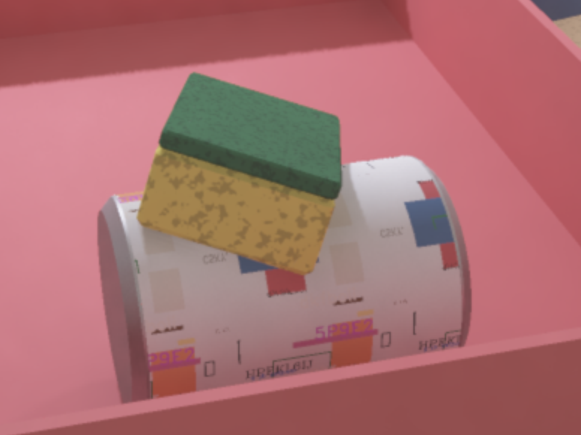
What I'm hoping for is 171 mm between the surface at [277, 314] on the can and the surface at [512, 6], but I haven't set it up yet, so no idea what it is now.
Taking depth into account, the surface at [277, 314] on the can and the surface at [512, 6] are 216 mm apart.
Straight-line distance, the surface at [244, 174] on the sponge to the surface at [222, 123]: 29 mm.
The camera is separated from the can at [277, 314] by 405 mm.
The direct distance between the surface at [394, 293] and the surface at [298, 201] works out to 45 mm.
